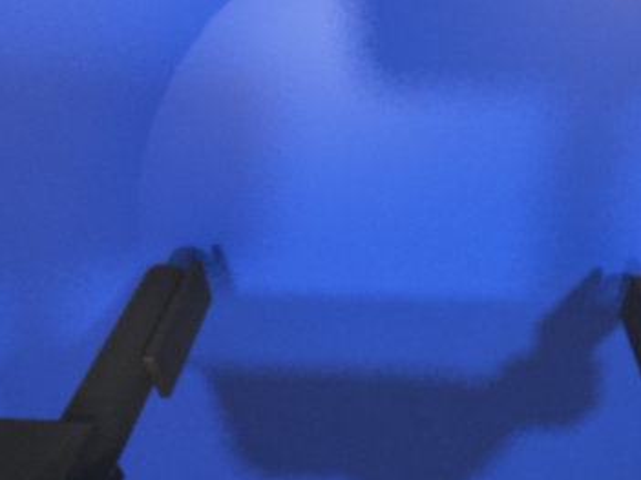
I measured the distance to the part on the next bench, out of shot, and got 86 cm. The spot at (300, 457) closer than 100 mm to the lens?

no

